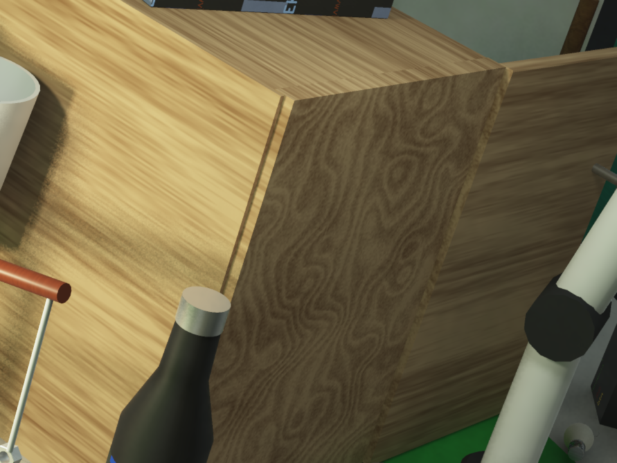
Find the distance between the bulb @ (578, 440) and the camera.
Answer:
Estimated at 153.7 cm.
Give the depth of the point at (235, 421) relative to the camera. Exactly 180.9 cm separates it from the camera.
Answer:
180.9 cm.
